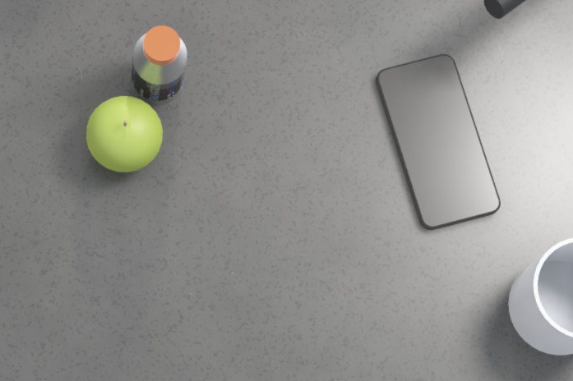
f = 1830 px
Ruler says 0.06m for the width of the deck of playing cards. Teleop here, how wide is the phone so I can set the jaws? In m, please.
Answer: 0.07
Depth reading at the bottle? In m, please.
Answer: 1.5
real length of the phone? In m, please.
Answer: 0.15
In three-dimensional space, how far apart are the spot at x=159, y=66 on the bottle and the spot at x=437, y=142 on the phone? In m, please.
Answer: 0.26
